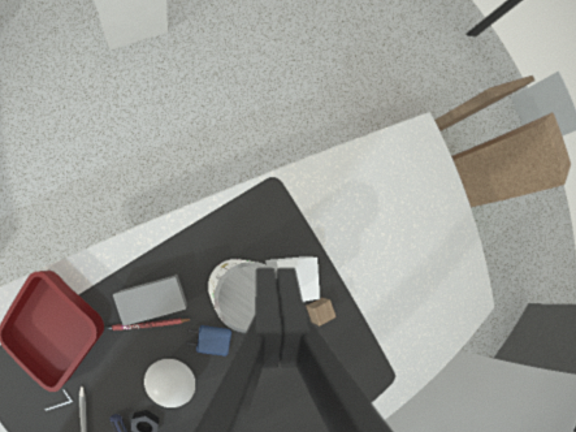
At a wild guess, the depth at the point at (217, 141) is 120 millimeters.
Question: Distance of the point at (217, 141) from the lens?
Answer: around 1081 millimeters

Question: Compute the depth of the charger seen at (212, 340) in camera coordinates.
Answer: around 333 millimeters

